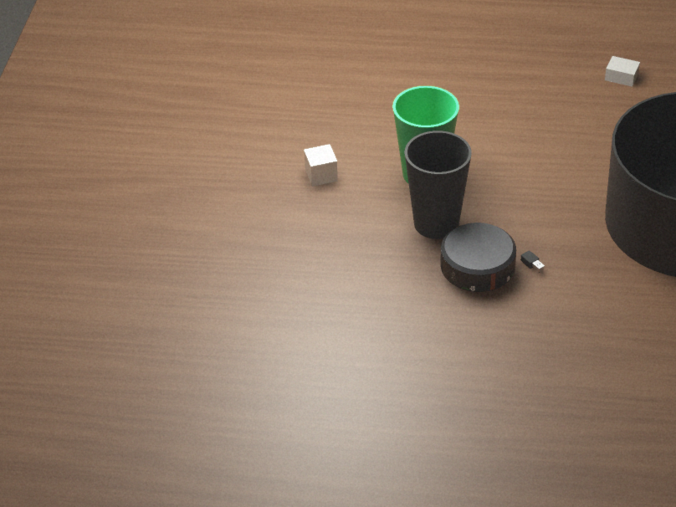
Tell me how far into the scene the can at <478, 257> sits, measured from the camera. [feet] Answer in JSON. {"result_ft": 5.4}
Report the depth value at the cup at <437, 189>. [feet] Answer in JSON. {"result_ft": 5.4}
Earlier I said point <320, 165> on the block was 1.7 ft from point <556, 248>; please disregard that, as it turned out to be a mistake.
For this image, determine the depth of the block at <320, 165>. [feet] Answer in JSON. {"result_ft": 5.8}
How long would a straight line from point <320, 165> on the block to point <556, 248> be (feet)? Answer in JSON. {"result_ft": 1}
